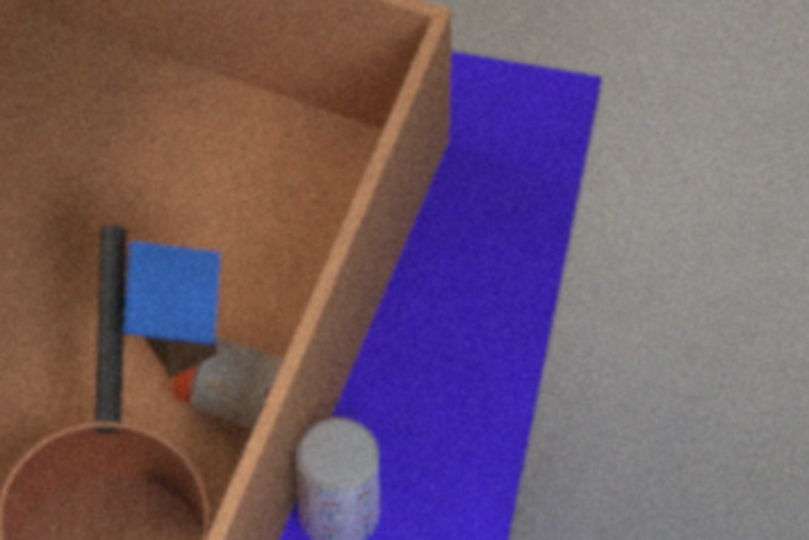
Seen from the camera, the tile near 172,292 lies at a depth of 3.48 m.
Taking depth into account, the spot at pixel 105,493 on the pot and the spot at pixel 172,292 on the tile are 0.19 m apart.
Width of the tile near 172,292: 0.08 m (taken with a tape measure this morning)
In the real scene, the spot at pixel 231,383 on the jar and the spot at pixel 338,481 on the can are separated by 0.16 m, point to point.
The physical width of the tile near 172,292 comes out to 0.08 m.
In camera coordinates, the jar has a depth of 3.7 m.
